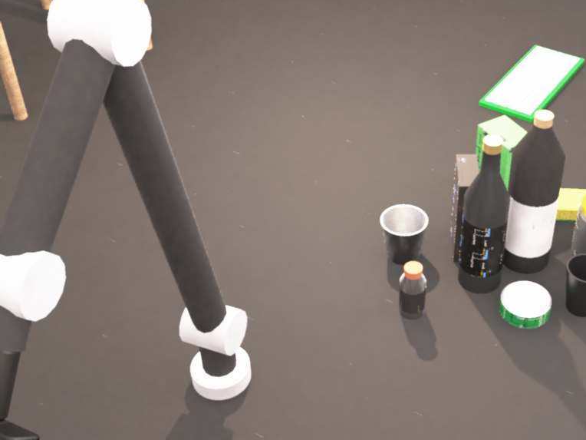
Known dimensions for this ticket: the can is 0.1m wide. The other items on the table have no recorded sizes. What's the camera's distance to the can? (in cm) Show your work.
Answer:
Real size = 10.0 cm (given)
Edges: (500, 300), (550, 309)
Apparent size = sqrt((550 - 500)^2 + (309 - 300)^2) = 51 px
Focal length ≈ 900 px
Depth = focal length * real size / apparent size = 900 * 10.0 / 51 = 176.5 cm
